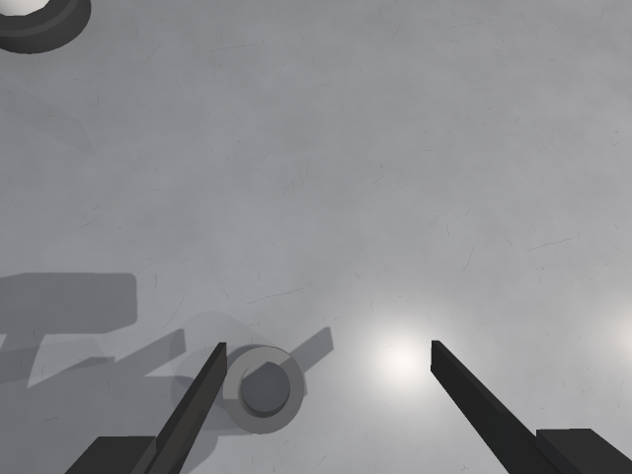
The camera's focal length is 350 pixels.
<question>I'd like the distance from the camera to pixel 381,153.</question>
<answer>Looks like 28.6 centimeters.</answer>
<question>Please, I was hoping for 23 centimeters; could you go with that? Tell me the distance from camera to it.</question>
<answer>It's roughly 28.6 centimeters from the lens.</answer>
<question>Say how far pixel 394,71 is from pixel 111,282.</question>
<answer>I get 28.6 centimeters.</answer>
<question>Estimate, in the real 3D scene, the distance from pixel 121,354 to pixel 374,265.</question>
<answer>Roughly 18.3 centimeters.</answer>
